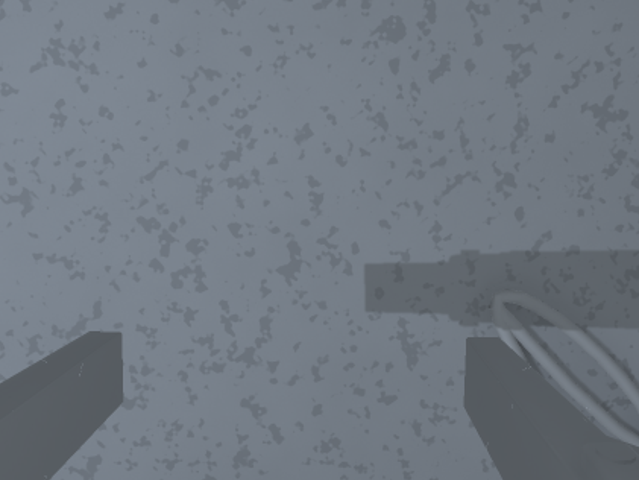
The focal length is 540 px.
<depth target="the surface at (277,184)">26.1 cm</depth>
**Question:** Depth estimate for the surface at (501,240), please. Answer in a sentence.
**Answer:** Measured from the camera, the surface at (501,240) is 26.5 cm away.

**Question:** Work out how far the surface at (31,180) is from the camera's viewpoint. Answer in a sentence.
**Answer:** The depth of the surface at (31,180) is 26.2 cm.

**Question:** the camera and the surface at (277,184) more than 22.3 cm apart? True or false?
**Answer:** true

